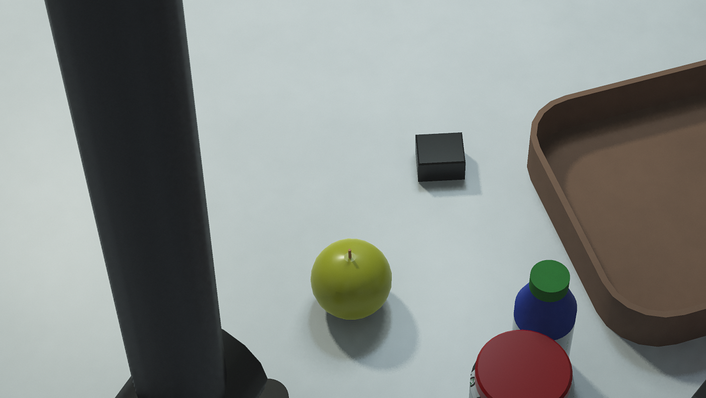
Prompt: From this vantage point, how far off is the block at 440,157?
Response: 1.25 meters

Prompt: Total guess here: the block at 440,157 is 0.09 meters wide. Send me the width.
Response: 0.04 meters

